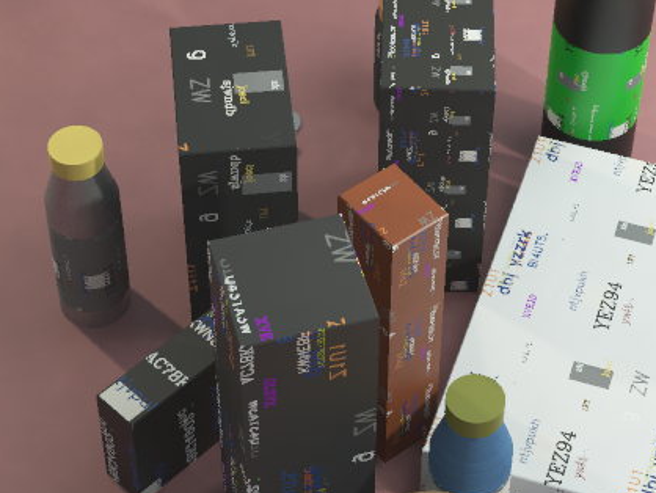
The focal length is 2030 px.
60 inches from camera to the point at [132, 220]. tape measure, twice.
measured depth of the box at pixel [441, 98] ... 52 inches
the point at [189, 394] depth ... 52 inches
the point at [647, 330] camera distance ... 55 inches
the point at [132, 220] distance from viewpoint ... 60 inches
